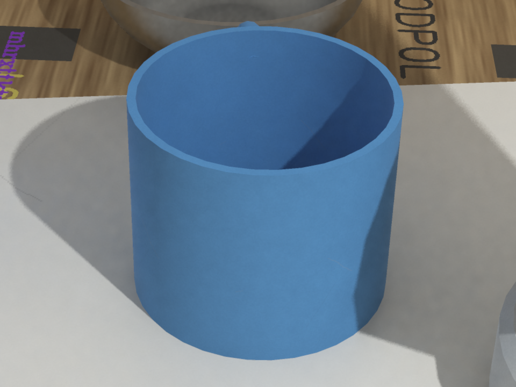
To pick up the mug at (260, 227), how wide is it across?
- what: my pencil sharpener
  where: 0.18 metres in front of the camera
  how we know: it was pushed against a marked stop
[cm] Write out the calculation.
Depth ≈ 45.4 cm
Edge pixels: (130, 178), (392, 204)
Span in the image = sqrt((392 - 130)^2 + (204 - 178)^2) = 263 px
Focal length ≈ 1360 px
Real span = depth * span in the image / focal length = 45.4 * 263 / 1360 = 8.8 cm
